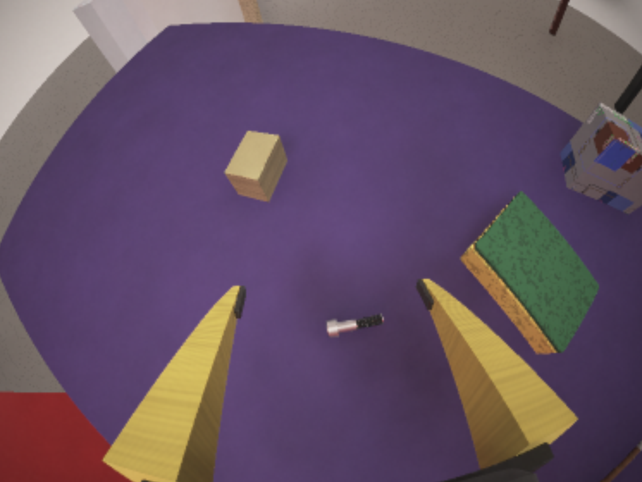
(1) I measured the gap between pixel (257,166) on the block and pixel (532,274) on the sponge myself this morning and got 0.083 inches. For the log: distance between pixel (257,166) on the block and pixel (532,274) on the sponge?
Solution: It looks closer to 8.3 inches, so I'd double-check that 0.083 inches.
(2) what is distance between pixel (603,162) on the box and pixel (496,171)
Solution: Just about 4.4 inches.
